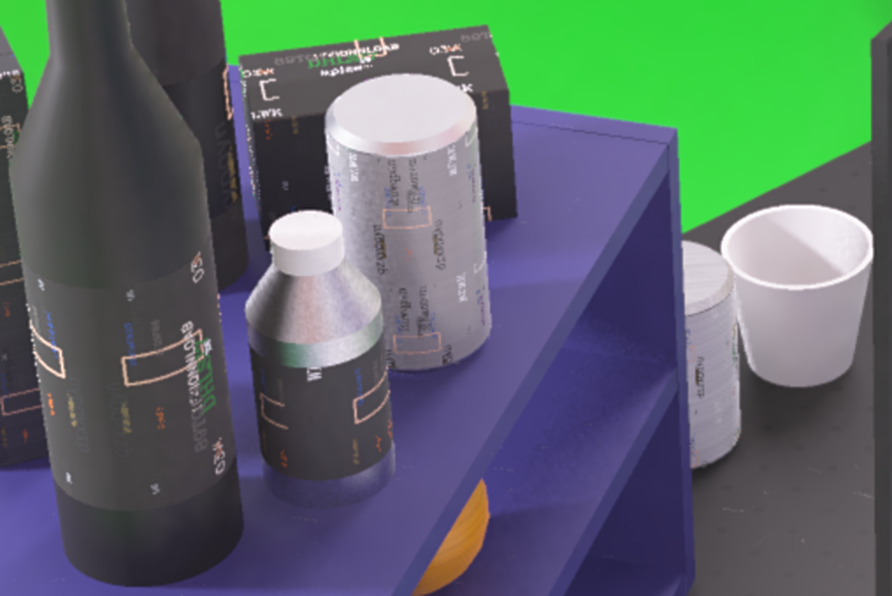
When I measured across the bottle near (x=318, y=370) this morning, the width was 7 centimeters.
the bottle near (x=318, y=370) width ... 7 centimeters
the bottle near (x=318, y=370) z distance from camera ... 213 centimeters
